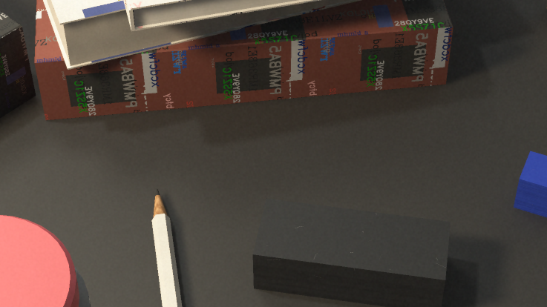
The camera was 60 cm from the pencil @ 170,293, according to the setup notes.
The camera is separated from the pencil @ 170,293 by 60 cm.
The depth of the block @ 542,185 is 63.2 cm.
